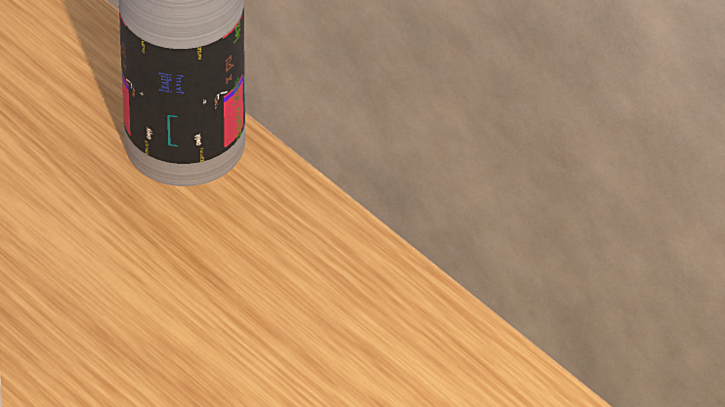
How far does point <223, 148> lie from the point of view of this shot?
2.1 metres or so.
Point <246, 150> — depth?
2.12 metres or so.
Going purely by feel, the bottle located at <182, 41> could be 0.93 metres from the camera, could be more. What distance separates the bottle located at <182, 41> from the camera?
Roughly 2.04 metres.
